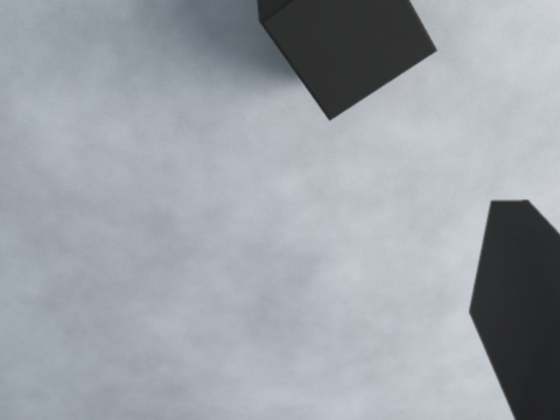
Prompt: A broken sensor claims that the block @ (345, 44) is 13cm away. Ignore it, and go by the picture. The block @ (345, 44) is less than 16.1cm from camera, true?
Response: nope

